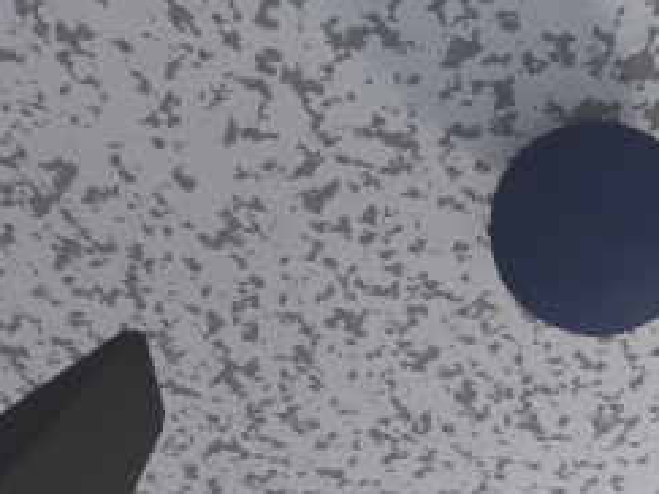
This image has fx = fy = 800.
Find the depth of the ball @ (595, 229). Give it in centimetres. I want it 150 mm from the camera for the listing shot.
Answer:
20.7
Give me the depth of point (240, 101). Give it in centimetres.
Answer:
28.1
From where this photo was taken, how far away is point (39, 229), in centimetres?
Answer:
33.6
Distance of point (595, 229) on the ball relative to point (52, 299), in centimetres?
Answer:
23.1
